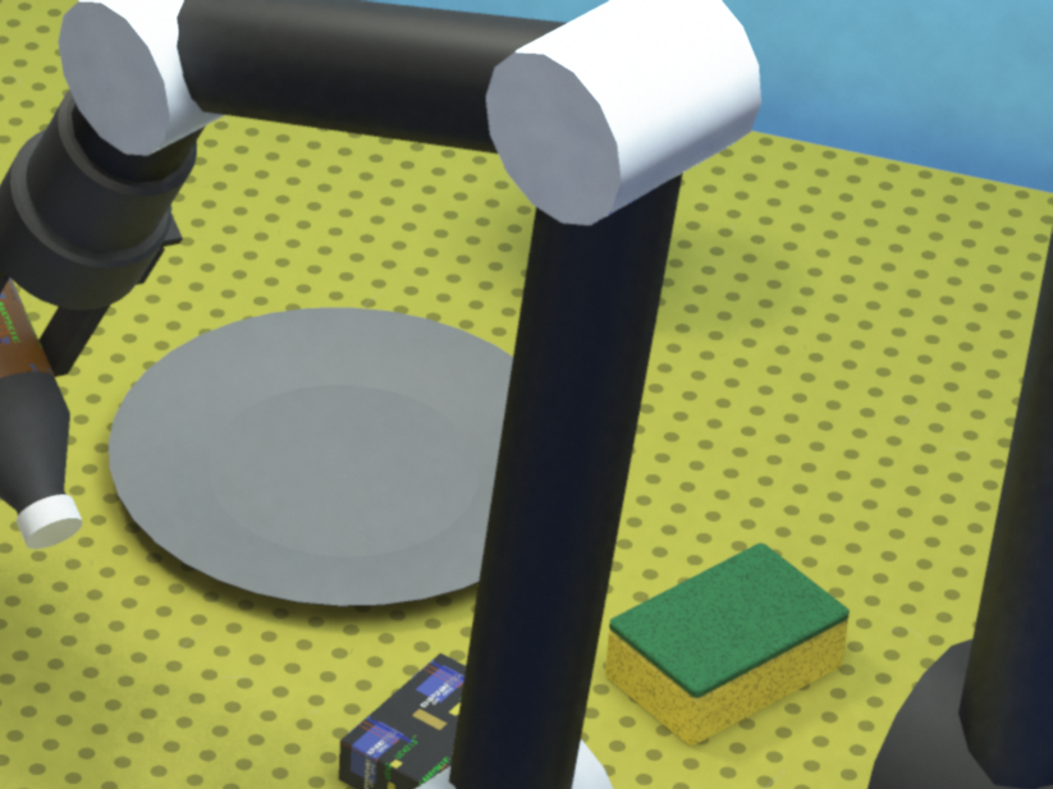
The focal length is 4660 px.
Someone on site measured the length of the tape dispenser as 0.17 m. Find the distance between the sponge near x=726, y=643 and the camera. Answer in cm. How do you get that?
True size ≈ 11.7 cm
Edges: (628, 694), (824, 590)
Size in the image = √((824 - 628)² + (694 - 590)²) = 222 px
Distance = focal length × true size / size in the image = 4660 × 11.7 / 222 = 245.6 cm
